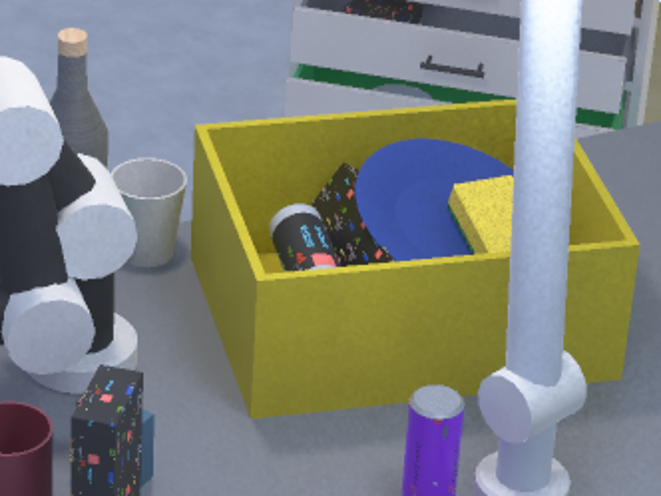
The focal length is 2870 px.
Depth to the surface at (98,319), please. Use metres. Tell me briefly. 2.92m.
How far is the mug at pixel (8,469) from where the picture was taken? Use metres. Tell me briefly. About 2.7m from the camera.
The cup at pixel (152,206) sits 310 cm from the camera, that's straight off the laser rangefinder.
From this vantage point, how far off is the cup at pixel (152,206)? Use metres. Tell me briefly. 3.1m from the camera.
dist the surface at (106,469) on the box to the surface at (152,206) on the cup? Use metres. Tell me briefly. Straight line: 0.51m.
